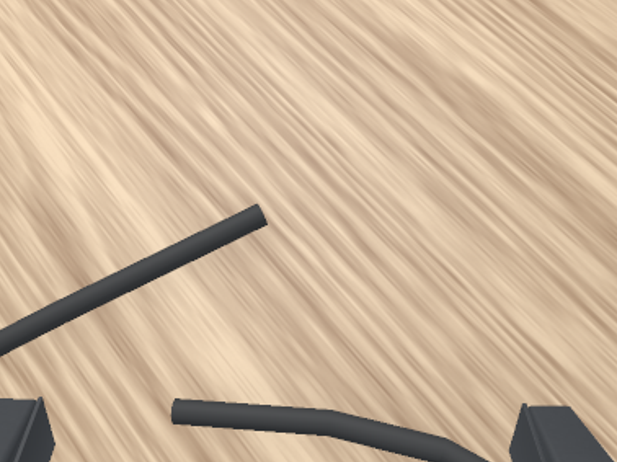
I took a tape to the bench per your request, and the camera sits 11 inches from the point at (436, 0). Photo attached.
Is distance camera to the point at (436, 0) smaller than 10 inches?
no

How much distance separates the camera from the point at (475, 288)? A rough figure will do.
9 inches

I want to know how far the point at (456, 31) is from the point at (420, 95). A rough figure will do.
1 inch

